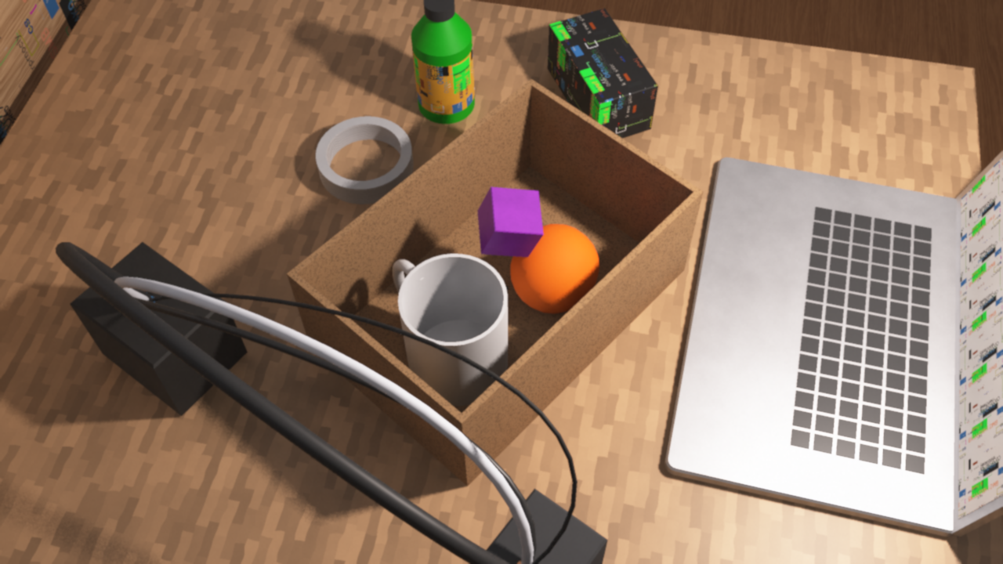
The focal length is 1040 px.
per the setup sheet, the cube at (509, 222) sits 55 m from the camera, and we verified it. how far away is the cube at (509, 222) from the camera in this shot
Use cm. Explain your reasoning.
55 m can't be right, so I'll go by the picture.
Real span ≈ 5.6 cm
Edges: (478, 222), (541, 222)
Apparent span = 541 - 478 = 63 px
Distance = focal length * real span / apparent span = 1040 * 5.6 / 63 = 92.4 cm
